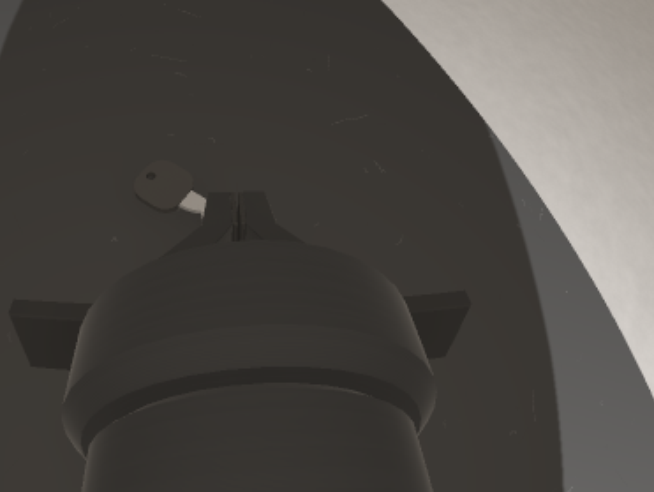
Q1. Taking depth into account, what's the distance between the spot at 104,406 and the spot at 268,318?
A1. about 34 millimetres

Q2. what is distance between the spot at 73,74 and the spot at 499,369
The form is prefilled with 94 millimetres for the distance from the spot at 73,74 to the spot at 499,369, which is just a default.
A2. about 240 millimetres

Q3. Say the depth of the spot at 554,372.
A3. about 199 millimetres

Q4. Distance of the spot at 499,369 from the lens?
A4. about 193 millimetres

